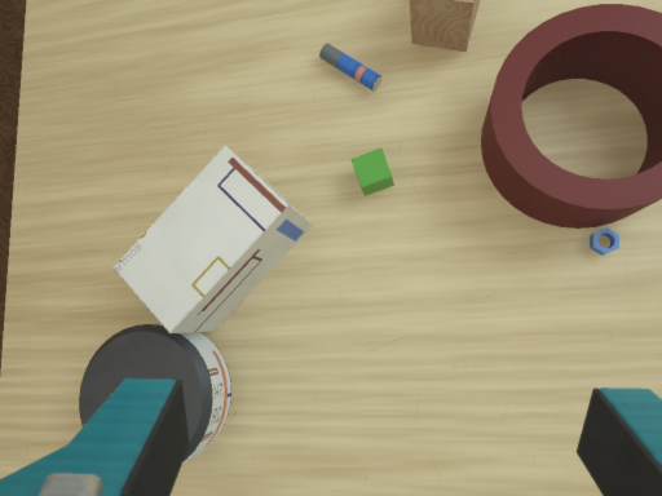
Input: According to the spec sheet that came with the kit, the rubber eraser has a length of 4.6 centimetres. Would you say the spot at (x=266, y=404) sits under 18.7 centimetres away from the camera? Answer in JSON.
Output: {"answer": false}
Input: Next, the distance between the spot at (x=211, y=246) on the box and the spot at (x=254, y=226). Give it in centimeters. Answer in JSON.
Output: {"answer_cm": 2.6}
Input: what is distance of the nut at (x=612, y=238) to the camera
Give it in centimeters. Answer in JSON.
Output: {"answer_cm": 26.1}
